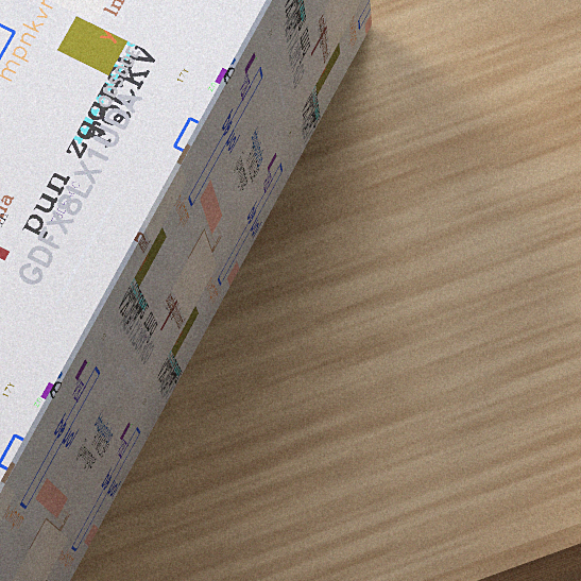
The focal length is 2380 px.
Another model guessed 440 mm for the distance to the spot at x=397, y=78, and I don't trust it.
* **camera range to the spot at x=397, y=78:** 529 mm
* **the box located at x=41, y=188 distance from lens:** 422 mm
